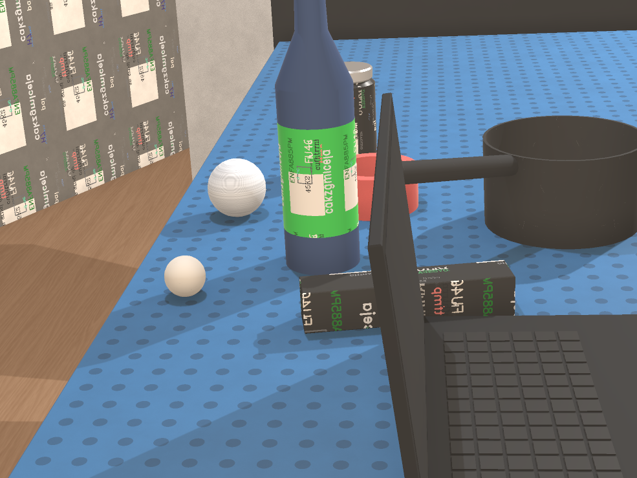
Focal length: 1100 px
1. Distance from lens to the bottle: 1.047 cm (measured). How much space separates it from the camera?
That 1.047 cm doesn't fit this picture. I'd estimate 1.047 m.
